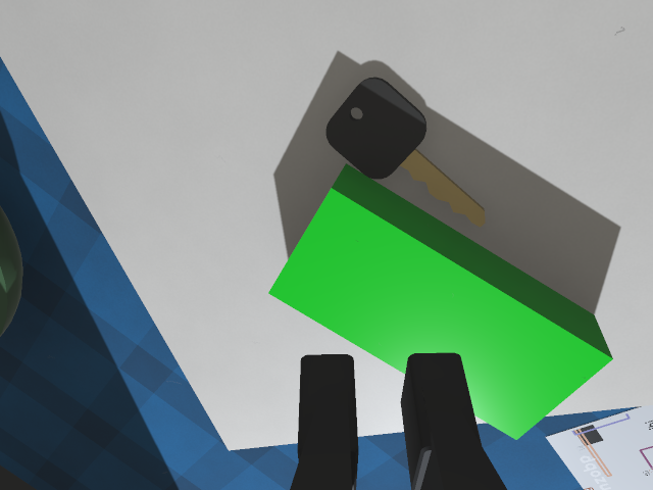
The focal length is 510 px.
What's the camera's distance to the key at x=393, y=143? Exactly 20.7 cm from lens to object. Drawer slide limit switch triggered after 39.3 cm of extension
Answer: 20.7 cm
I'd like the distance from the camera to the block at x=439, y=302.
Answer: 20.5 cm
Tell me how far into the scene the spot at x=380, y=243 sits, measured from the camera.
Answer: 19.9 cm
